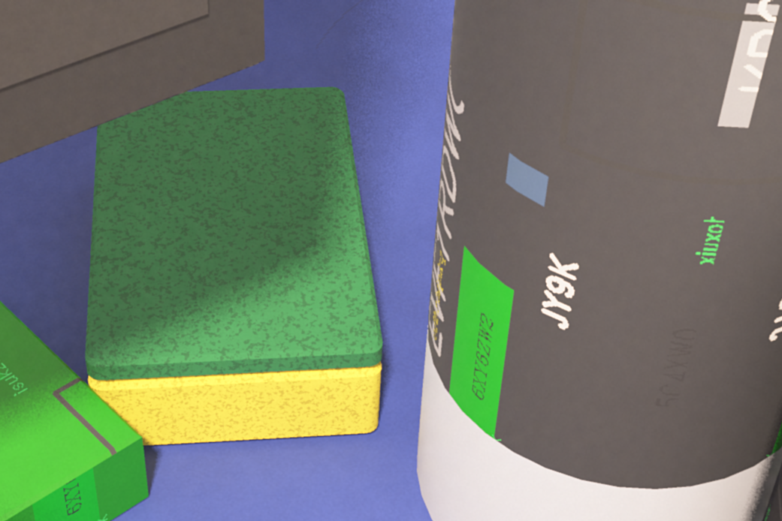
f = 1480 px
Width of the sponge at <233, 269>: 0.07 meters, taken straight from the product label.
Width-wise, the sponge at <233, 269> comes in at 0.07 meters.
